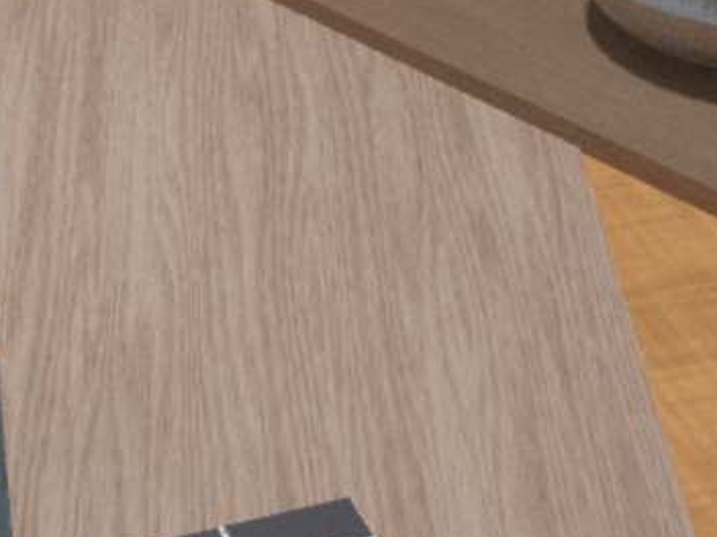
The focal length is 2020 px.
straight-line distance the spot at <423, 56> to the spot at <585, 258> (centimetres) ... 11.9
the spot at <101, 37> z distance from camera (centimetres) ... 69.8
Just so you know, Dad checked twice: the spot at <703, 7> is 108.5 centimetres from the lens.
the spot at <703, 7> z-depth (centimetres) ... 108.5
